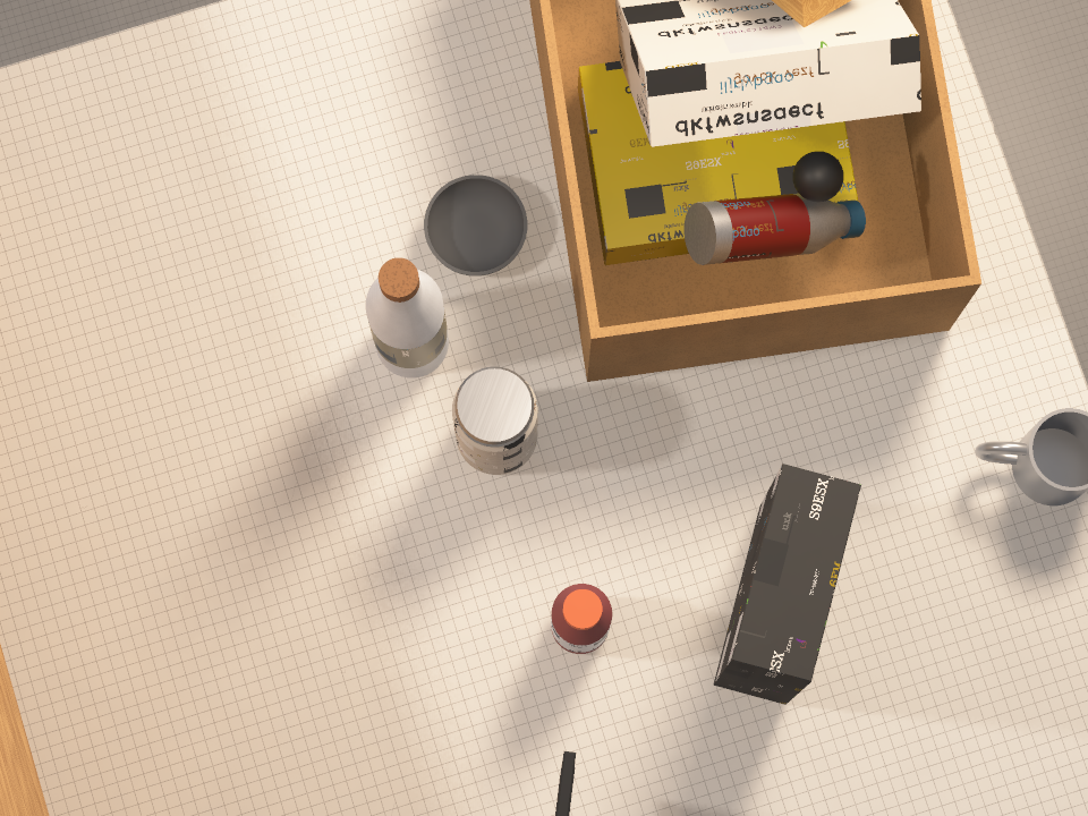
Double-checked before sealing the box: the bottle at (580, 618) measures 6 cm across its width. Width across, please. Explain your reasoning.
True size = 6.0 cm, as given
Answer: 6.0 cm
